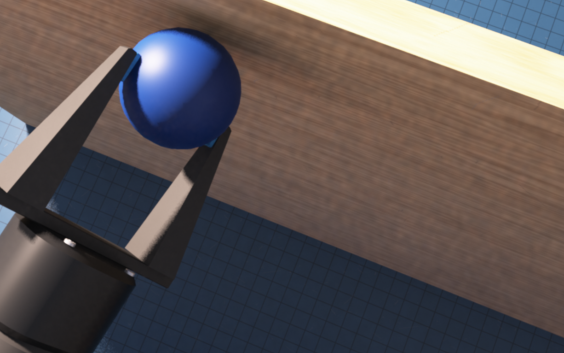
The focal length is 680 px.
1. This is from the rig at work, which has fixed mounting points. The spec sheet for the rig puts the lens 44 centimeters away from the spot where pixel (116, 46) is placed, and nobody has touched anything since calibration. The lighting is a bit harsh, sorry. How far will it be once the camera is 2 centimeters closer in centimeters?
42 centimeters
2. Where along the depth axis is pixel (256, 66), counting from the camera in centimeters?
36.5 centimeters
